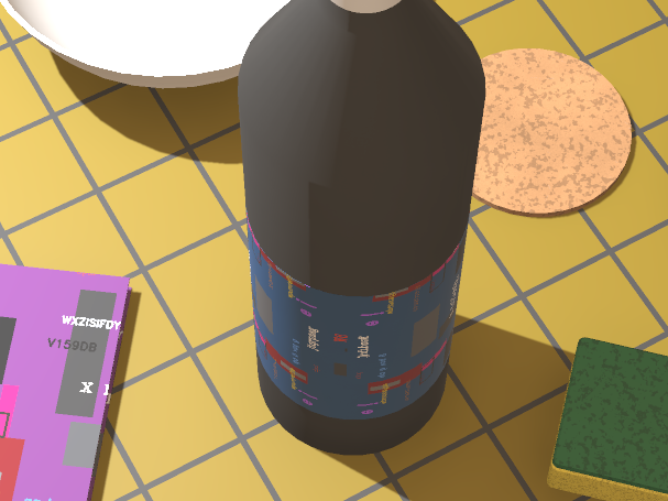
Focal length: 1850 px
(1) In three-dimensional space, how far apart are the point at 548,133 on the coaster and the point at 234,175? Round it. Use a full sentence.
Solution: As the crow flies, the point at 548,133 on the coaster to the point at 234,175 is 6 inches.
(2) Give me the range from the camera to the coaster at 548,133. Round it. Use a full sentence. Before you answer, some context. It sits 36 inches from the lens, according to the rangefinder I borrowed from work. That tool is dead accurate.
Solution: The coaster at 548,133 sits 36 inches from the camera.
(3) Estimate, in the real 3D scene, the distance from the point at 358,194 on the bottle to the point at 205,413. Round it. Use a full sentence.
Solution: The straight-line distance between the point at 358,194 on the bottle and the point at 205,413 is 9 inches.
